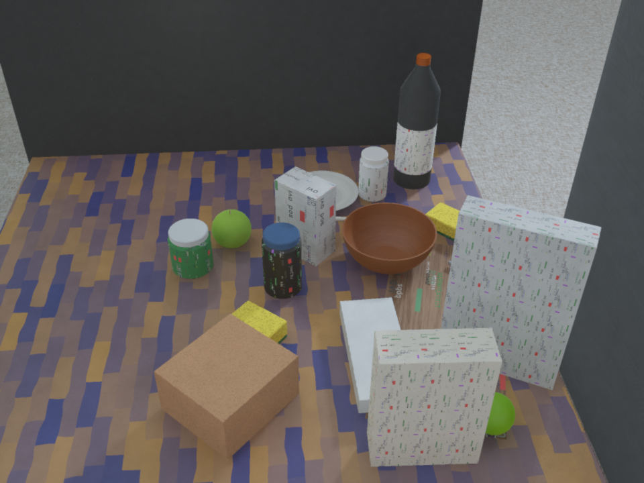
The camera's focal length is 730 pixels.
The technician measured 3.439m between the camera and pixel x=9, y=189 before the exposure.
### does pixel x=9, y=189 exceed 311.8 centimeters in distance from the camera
yes

